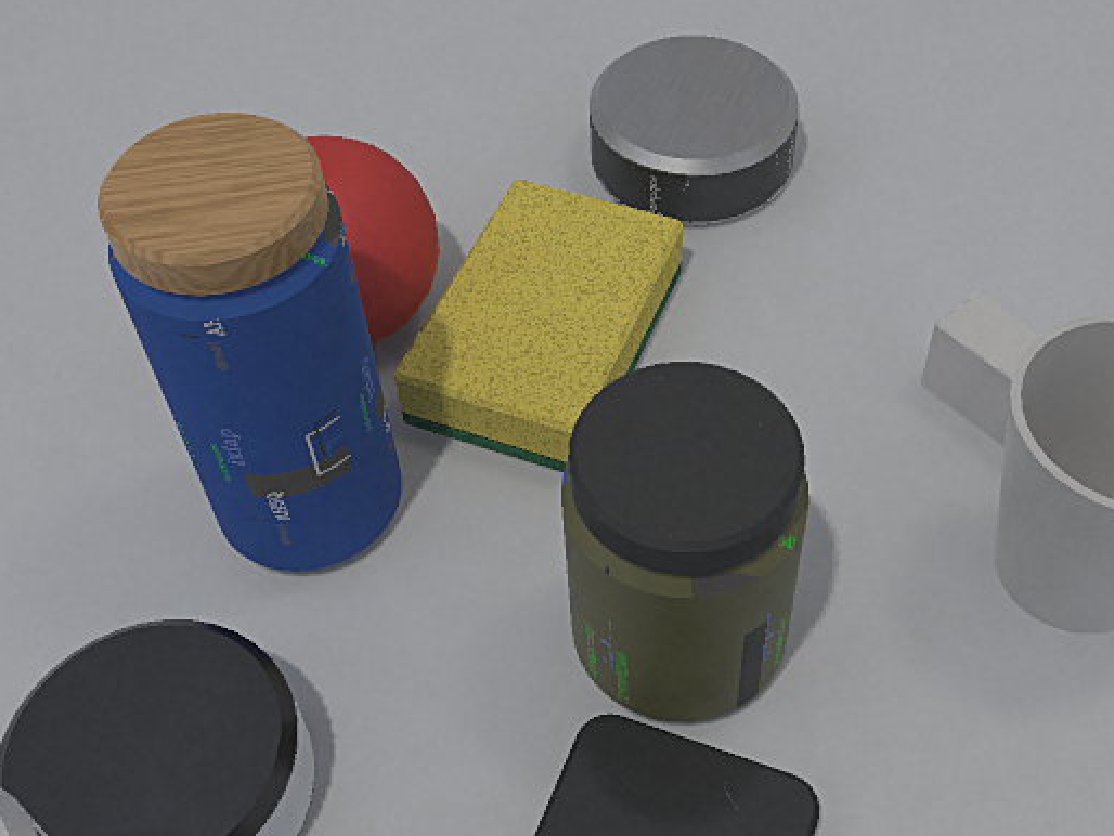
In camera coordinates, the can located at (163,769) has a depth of 0.393 meters.
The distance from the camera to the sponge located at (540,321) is 0.505 meters.
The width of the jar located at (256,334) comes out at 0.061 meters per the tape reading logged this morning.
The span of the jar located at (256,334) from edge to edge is 0.061 meters.
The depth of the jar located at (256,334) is 0.377 meters.
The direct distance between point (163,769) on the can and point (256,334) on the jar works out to 0.125 meters.
